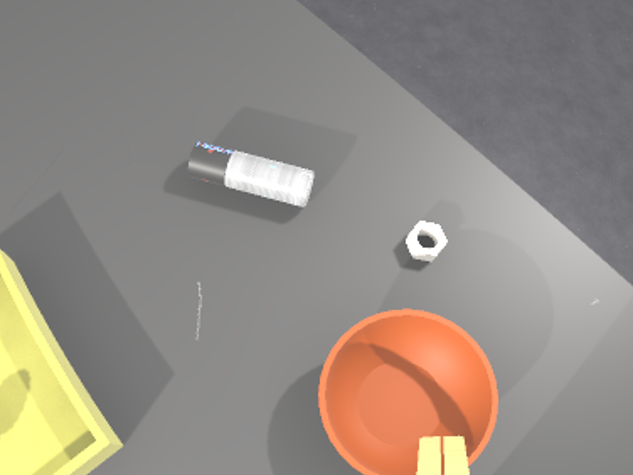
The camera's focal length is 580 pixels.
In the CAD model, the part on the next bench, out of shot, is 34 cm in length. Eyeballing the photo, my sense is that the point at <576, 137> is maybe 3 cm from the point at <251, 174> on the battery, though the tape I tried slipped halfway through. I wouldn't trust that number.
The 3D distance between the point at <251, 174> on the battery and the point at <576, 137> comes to 130 cm.
